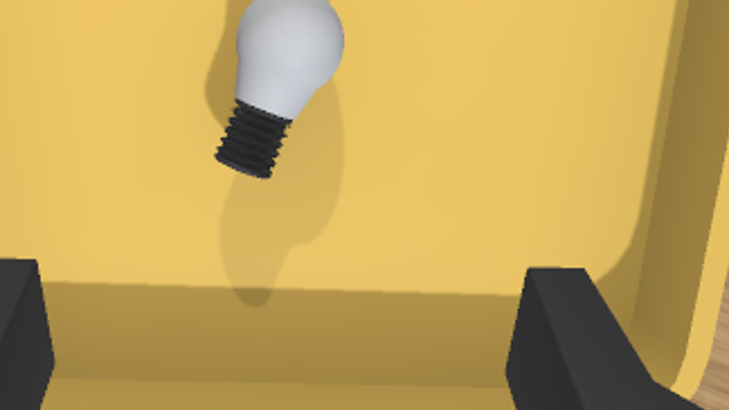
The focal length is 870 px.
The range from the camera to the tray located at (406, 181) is 255mm.
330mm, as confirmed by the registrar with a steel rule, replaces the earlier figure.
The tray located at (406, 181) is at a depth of 330mm.
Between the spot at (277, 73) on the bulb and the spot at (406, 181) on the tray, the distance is 74mm.
